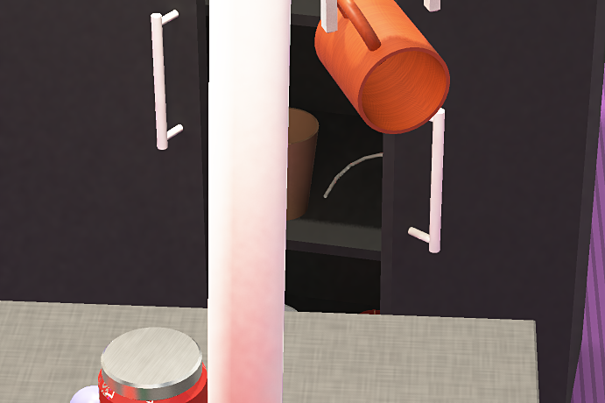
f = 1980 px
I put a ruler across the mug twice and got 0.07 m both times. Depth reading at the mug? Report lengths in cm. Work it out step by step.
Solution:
Actual size ≈ 7.0 cm (from the question)
Edges: (341, 88), (415, 27)
Size in pixels = √((415 − 341)² + (88 − 27)²) = 96 px
Distance = focal length × actual size ÷ size in pixels = 1980 × 7.0 ÷ 96 = 144.4 cm
